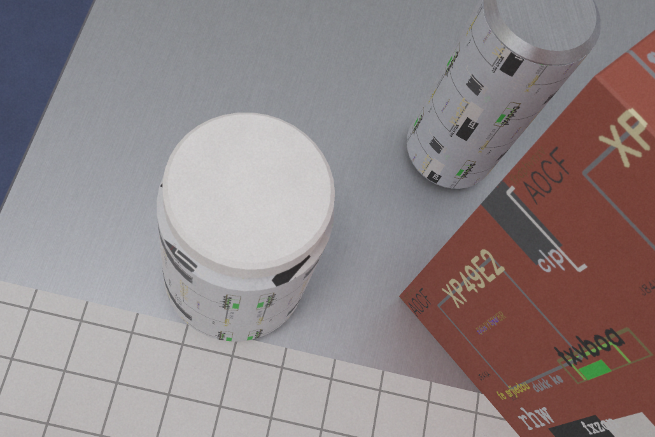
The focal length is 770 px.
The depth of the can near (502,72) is 0.338 meters.
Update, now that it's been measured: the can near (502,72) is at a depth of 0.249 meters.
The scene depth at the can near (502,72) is 0.249 meters.
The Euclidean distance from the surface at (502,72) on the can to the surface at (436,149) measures 0.06 meters.
